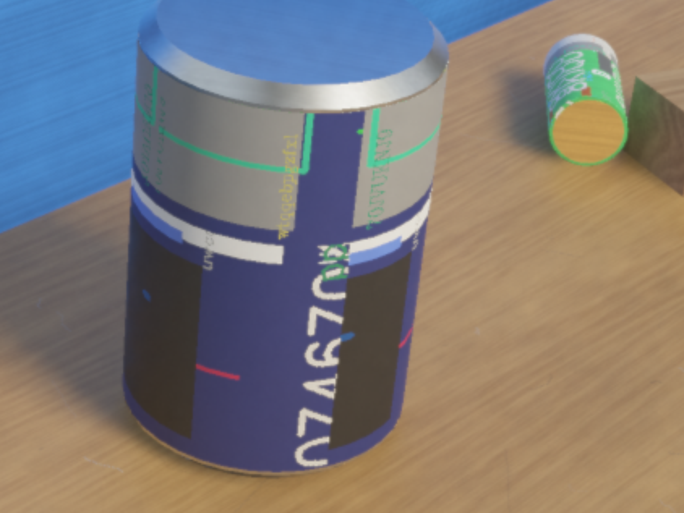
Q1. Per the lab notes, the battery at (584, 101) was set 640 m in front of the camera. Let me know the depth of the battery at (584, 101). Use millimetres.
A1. 640 m can't be right. It looks like about 638mm.

